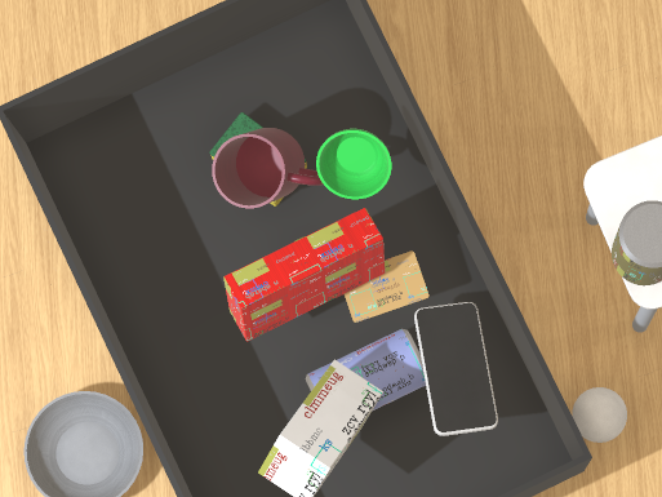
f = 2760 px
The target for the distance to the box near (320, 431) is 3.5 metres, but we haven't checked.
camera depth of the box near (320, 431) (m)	2.8
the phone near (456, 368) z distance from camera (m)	2.9
